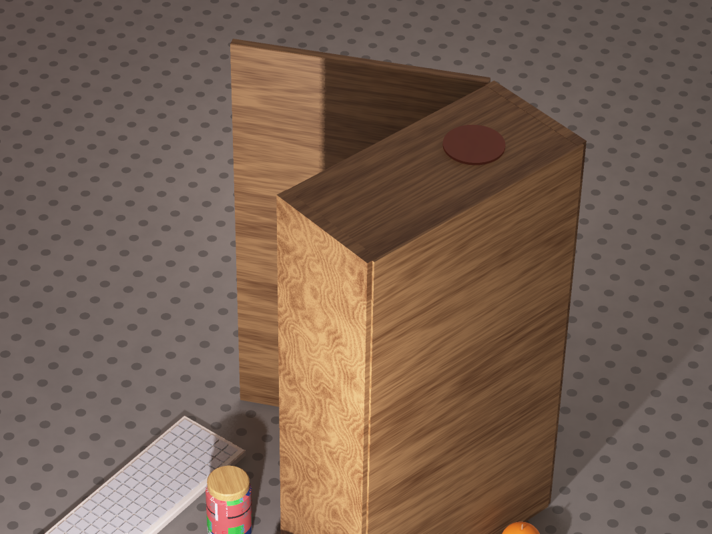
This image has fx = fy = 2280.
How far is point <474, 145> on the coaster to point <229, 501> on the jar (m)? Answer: 0.7 metres
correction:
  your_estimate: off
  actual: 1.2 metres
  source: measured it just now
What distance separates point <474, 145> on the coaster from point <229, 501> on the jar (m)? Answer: 1.2 metres
